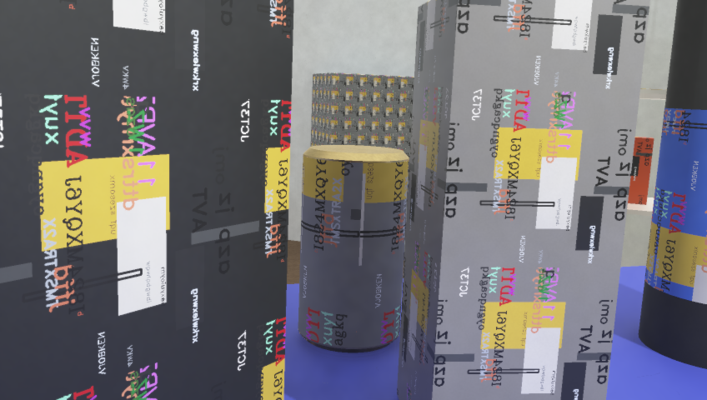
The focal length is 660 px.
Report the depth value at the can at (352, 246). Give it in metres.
0.39 m.
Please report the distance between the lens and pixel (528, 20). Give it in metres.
0.25 m.
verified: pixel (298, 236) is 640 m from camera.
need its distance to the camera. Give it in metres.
That 640 m doesn't fit this picture. I'd estimate 3.87 m.
